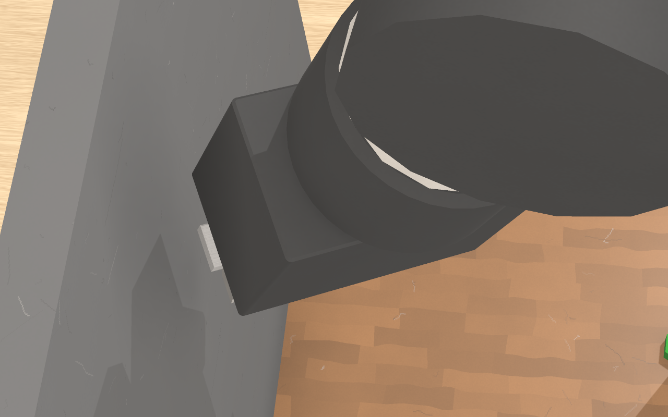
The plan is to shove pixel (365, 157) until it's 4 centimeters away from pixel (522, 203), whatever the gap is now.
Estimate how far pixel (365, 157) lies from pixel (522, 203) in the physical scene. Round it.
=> 5 centimeters
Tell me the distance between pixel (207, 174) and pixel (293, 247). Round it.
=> 6 centimeters
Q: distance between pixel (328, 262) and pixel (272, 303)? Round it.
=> 4 centimeters
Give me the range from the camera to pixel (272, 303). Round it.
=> 44 centimeters
